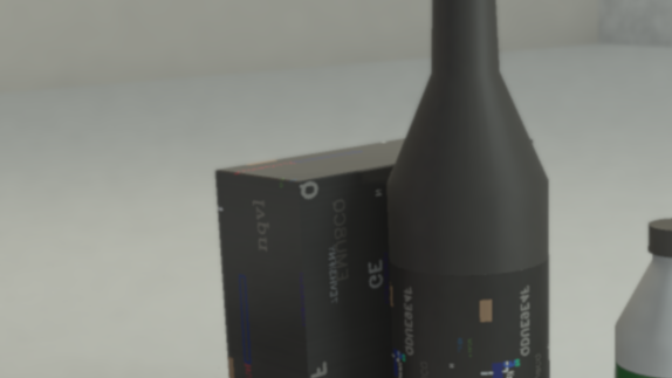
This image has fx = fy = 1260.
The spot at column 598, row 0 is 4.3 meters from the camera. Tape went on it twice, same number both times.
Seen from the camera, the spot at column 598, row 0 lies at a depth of 4.3 meters.
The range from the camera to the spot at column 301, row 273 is 0.58 meters.
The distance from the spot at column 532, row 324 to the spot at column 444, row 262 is 0.05 meters.
